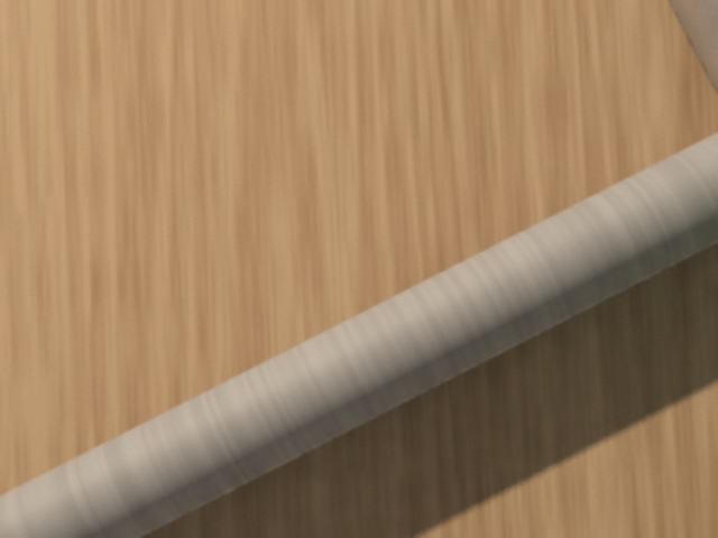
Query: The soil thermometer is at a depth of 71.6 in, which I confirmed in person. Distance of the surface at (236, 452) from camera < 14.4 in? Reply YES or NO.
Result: YES
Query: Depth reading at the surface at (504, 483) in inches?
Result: about 13.4 in
